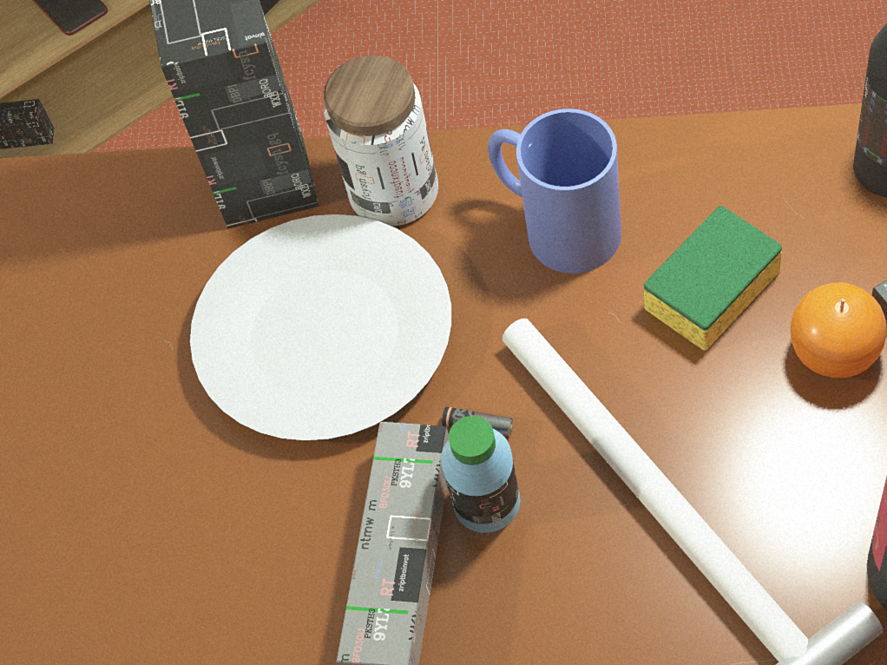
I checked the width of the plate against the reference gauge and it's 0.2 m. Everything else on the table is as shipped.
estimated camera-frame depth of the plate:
1.32 m
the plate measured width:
0.2 m
